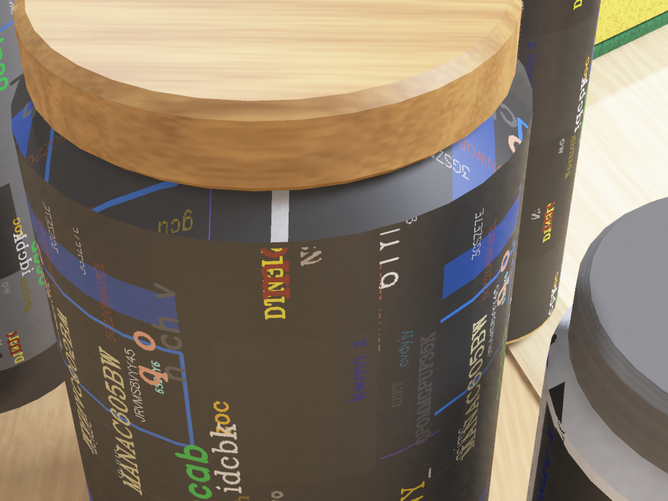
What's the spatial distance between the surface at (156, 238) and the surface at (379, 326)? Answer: 1.5 inches.
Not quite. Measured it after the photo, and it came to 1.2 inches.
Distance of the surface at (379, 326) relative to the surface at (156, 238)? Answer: 1.2 inches.
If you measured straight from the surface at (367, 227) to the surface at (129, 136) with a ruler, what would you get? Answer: 1.2 inches.
